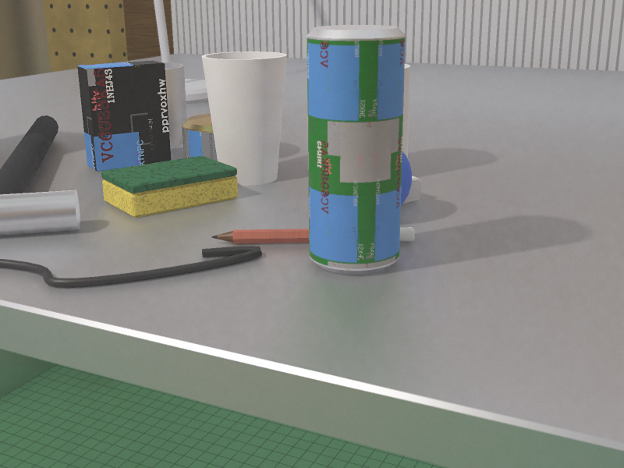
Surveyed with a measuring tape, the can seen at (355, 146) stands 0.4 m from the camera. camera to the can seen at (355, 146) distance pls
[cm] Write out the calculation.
Depth = 40.0 cm (your figure)
So the depth is 40.0 cm.
